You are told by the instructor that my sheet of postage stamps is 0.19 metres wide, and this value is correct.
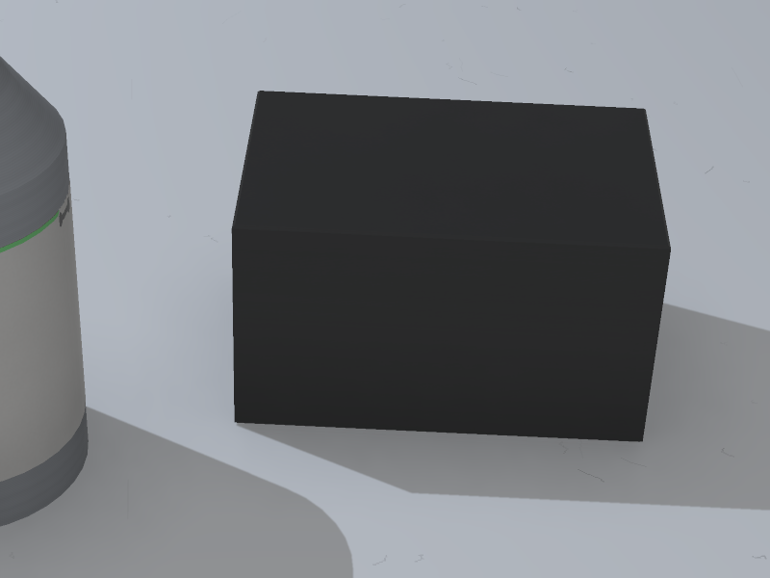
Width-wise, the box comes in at 0.12 metres.
